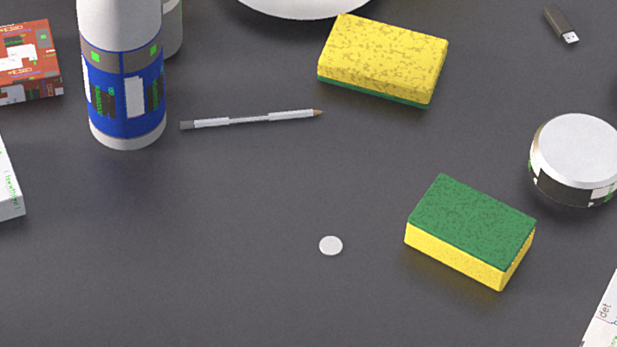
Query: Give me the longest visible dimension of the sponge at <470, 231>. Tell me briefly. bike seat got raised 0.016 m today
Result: I make the sponge at <470, 231> about 0.1 m.
